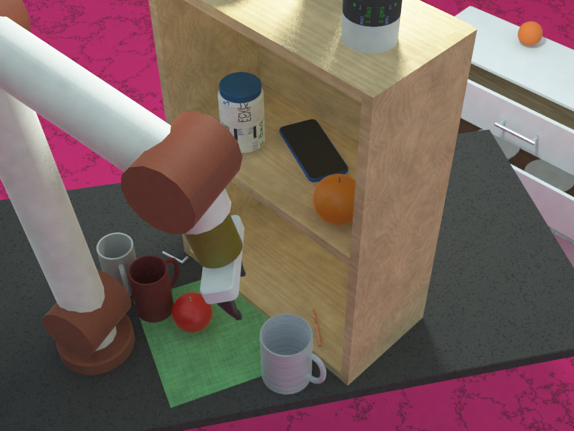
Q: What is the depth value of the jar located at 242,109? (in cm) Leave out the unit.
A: 130
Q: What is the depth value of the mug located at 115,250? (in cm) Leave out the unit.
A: 157
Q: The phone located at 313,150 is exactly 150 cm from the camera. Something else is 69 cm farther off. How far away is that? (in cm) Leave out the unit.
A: 219
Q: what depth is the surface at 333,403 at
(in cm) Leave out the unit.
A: 249
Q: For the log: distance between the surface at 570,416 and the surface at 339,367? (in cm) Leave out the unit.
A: 120
